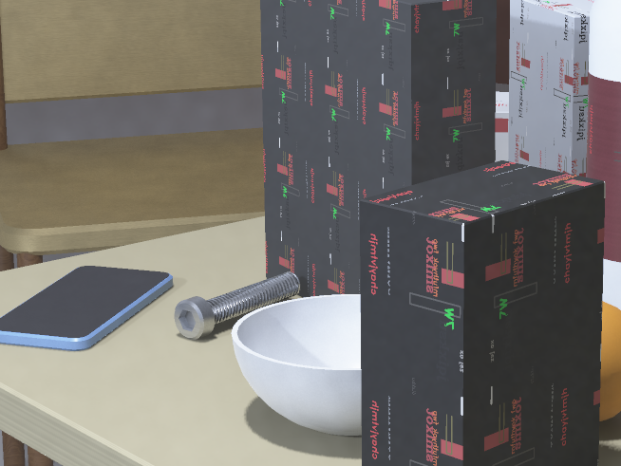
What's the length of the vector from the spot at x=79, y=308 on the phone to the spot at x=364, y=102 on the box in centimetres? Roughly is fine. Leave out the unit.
22
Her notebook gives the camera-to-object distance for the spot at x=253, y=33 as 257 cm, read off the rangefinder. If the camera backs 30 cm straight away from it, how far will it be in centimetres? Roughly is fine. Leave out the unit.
287
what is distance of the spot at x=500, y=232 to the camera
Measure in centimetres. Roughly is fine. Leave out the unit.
92
